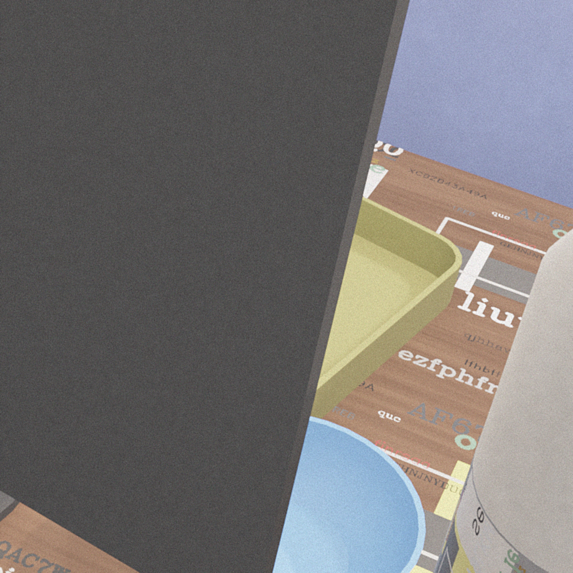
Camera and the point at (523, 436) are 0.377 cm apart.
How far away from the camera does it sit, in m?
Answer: I think there's been a mix-up: it looks like 0.377 meters, not 0.377 cm.
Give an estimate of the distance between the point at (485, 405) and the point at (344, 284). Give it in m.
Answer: 0.119 meters.
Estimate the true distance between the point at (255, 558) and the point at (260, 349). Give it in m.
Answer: 0.08 meters.
